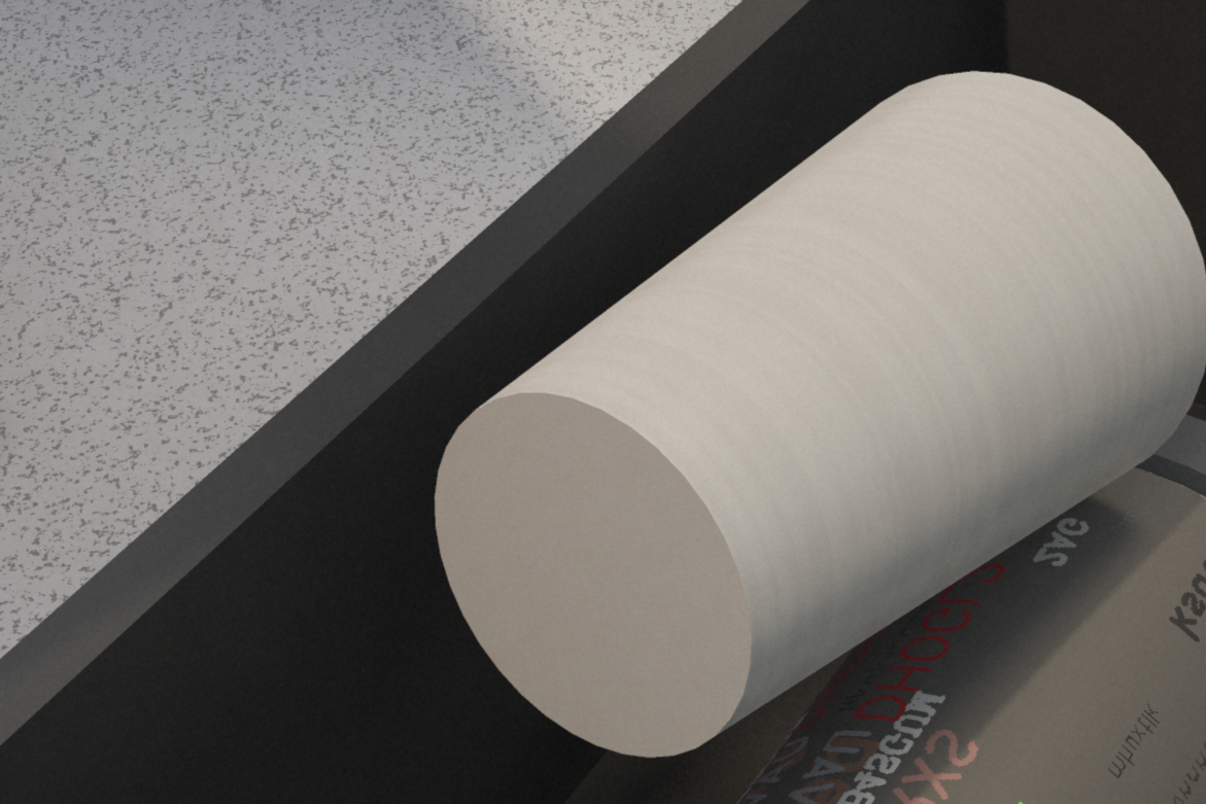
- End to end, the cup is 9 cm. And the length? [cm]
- 9 cm.
